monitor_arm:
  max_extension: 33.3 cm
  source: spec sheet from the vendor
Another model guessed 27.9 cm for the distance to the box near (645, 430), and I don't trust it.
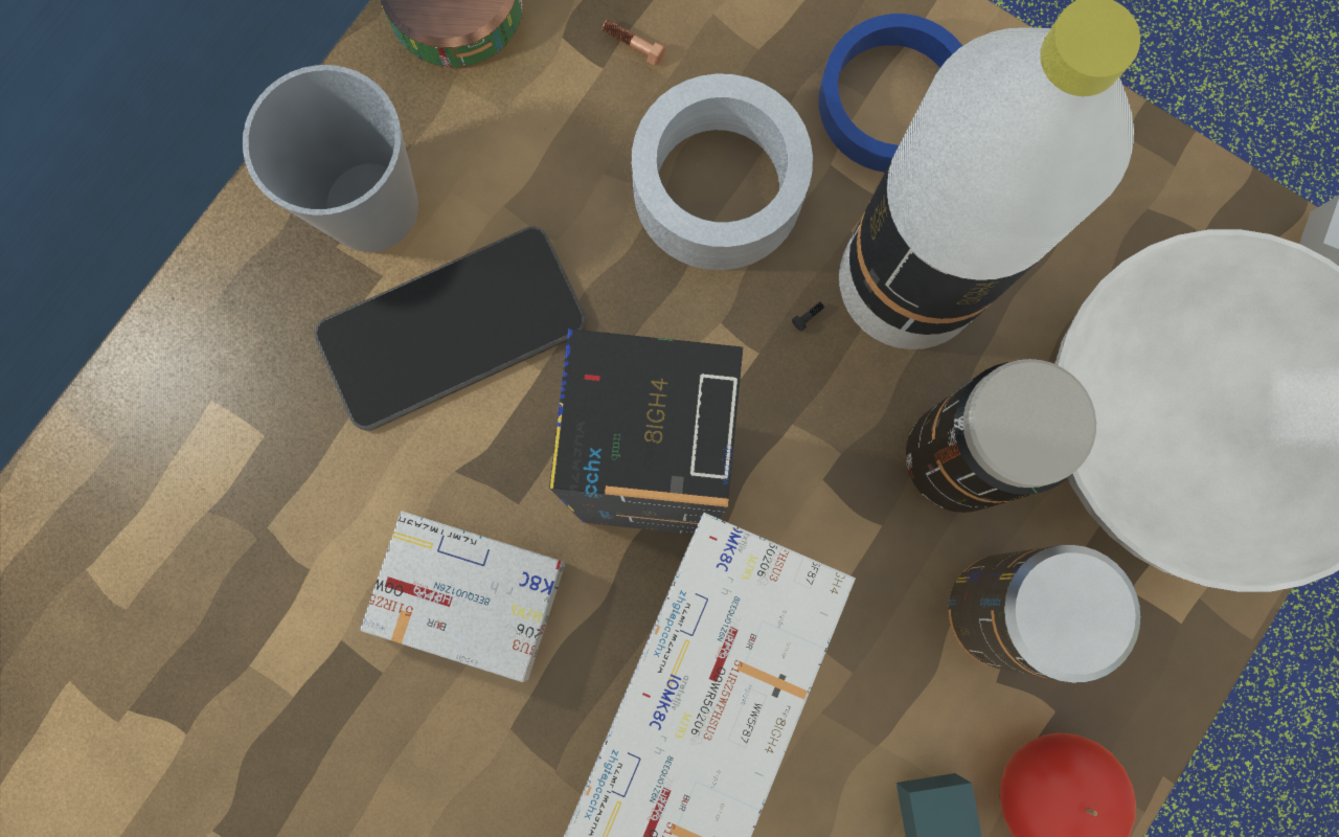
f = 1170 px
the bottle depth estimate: 46.5 cm
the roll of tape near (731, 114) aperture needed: 10.3 cm
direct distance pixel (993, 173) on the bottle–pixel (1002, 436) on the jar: 14.4 cm
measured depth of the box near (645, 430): 48.6 cm
